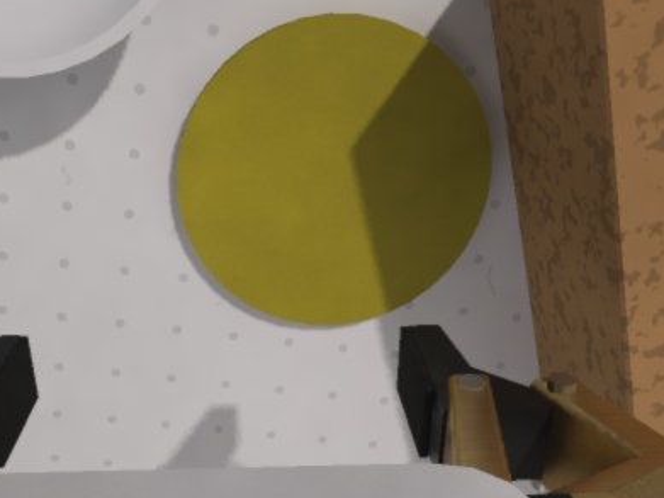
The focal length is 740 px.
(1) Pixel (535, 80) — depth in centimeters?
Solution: 17.9 centimeters.
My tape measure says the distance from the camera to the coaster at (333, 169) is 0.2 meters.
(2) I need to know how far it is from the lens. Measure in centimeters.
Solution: 20 centimeters.
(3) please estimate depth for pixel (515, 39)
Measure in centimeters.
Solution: 18.3 centimeters.
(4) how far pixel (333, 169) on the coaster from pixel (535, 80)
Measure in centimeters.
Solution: 5.4 centimeters.
